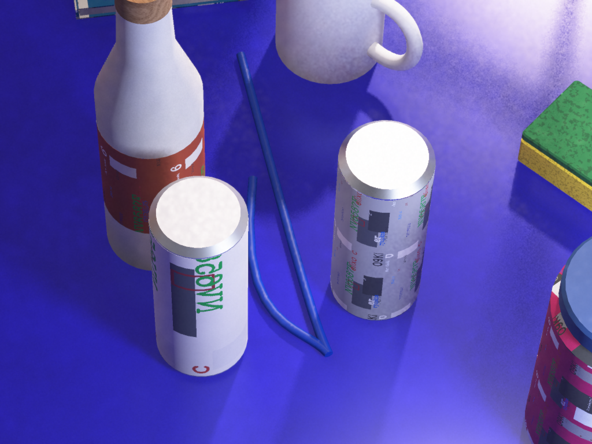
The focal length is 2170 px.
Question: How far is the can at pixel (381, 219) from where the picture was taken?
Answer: 1.179 m

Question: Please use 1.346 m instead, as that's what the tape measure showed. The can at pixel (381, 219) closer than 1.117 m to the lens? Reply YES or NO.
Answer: NO

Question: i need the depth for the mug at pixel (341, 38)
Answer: 1.52 m

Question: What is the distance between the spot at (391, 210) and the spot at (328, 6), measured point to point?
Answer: 0.211 m

